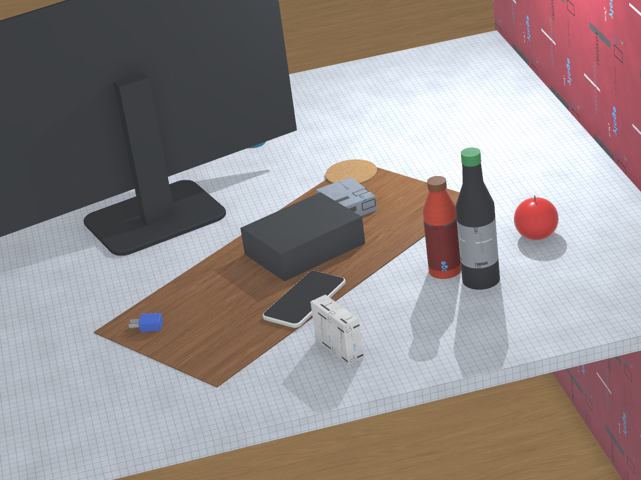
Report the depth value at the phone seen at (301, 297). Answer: about 8.7 ft
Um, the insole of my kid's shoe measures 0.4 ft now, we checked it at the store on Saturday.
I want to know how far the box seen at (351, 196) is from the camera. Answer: about 9.5 ft
